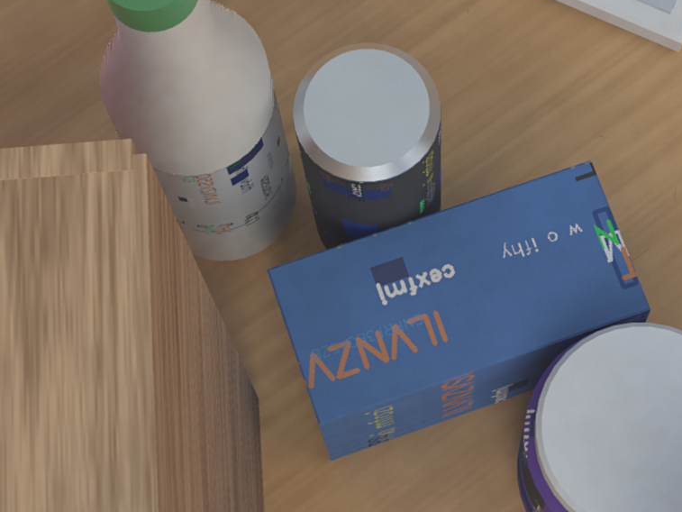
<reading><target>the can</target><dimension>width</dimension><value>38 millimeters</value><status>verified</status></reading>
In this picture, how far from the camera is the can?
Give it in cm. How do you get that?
True size = 3.8 cm (your figure)
Edges: (301, 155), (440, 124)
Size in the image = sqrt((440 - 301)^2 + (155 - 124)^2) = 142 px
Focal length ≈ 1890 px
Depth = focal length * true size / size in the image = 1890 * 3.8 / 142 = 50.6 cm
